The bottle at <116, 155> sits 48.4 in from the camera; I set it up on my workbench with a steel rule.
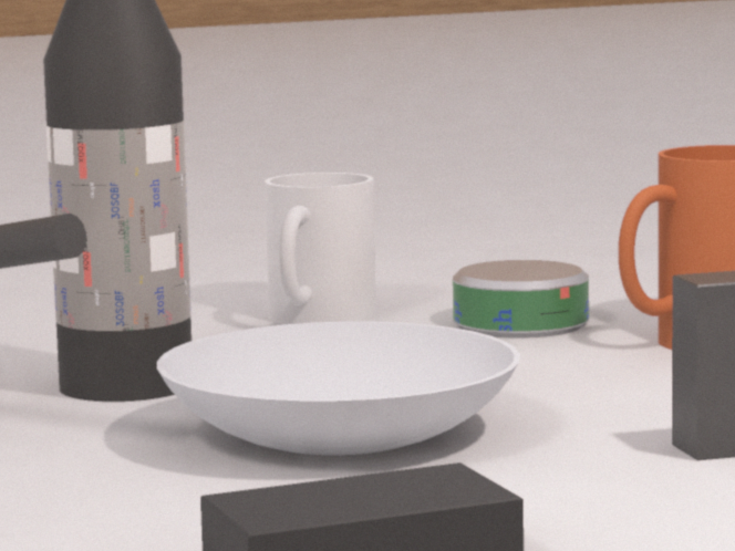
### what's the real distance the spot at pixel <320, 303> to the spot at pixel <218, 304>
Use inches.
4.6 in.

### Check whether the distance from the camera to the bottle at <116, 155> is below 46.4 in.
No.

